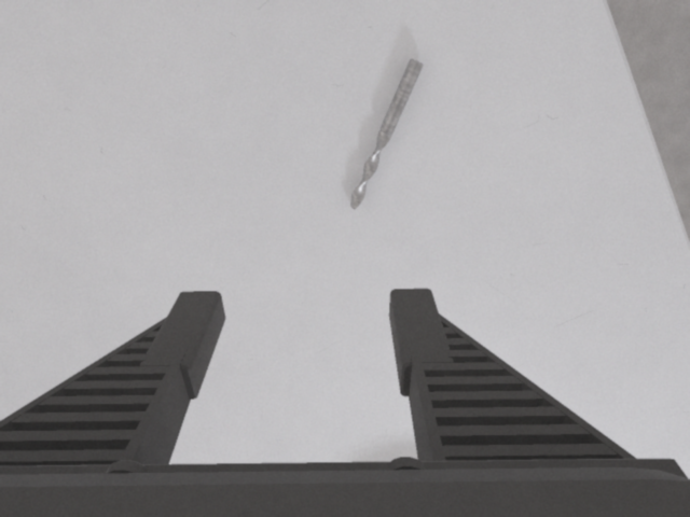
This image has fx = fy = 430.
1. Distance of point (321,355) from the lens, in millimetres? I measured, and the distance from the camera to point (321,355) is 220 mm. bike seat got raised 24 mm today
220
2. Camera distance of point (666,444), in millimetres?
262
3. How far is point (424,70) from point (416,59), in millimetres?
5
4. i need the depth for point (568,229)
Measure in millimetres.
187
